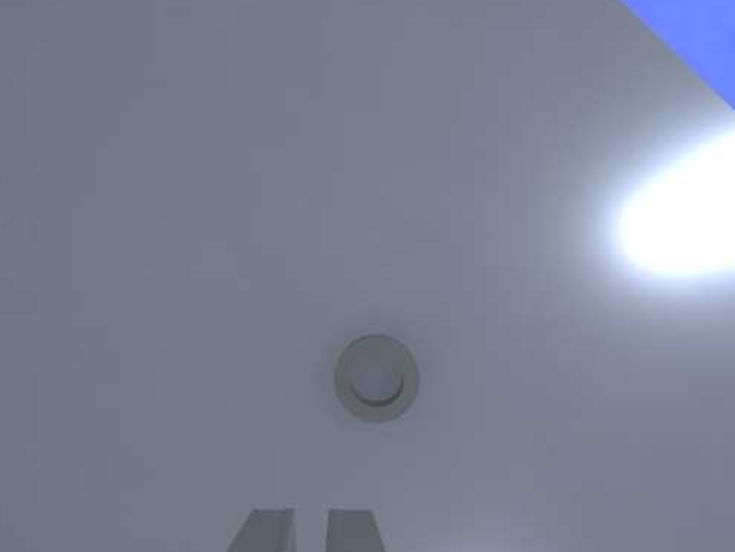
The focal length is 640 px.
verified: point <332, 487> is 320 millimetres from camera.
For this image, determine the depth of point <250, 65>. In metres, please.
approximately 0.322 m
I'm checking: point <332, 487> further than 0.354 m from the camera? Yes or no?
no
